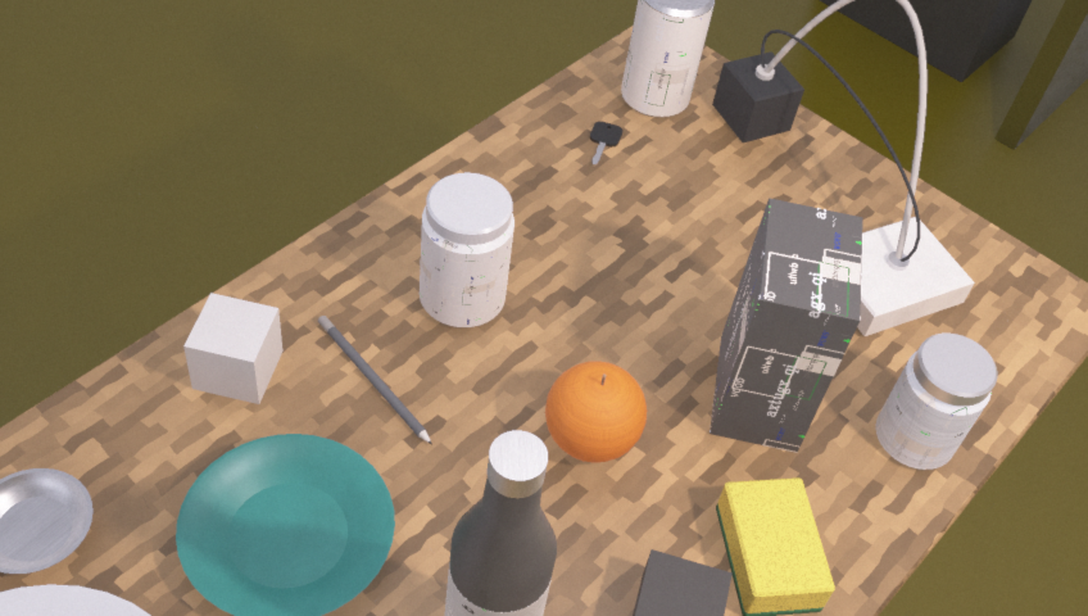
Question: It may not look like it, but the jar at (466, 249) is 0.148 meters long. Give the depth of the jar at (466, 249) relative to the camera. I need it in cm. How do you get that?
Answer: Real size = 14.8 cm (from the question)
Endpoints: (461, 326), (471, 173)
Size in pixels = √((471 − 461)² + (326 − 173)²) = 153 px
Focal length ≈ 1230 px
Distance = focal length × real size ÷ size in pixels = 1230 × 14.8 ÷ 153 = 119.0 cm
